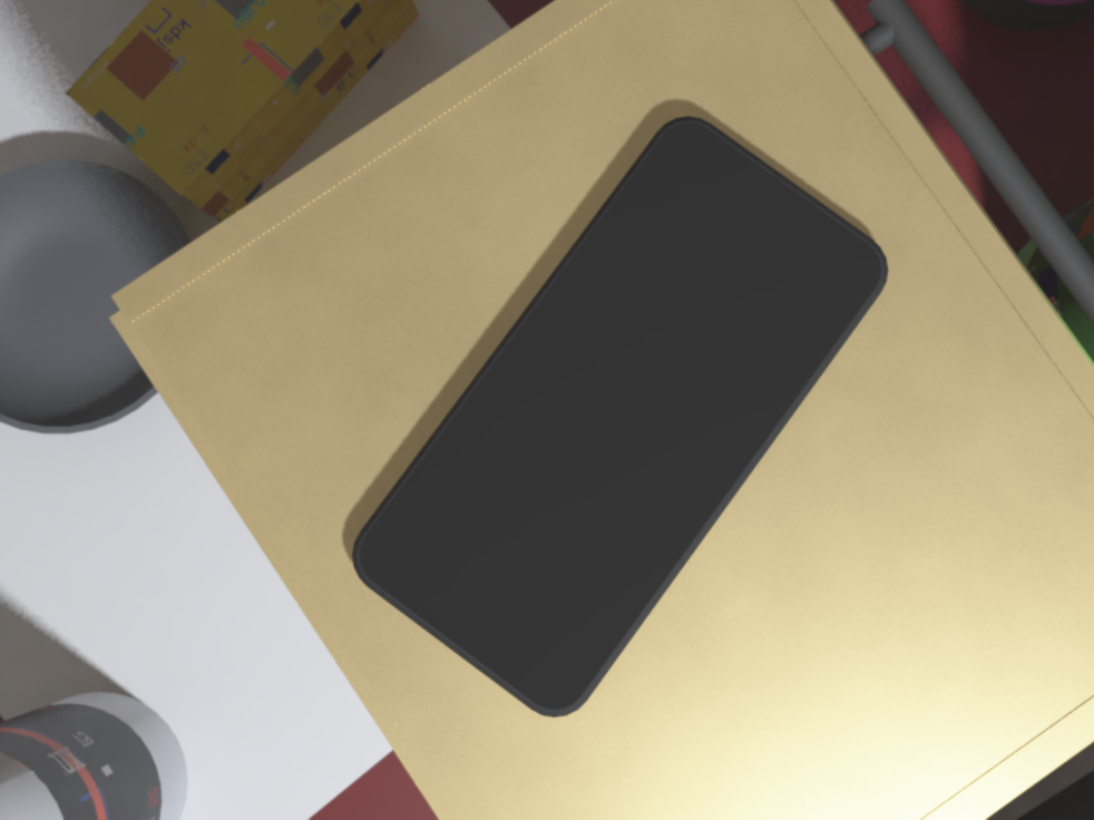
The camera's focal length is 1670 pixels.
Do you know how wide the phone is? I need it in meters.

0.07

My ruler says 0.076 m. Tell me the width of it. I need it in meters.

0.076

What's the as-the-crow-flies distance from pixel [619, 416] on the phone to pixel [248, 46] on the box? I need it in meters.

0.335

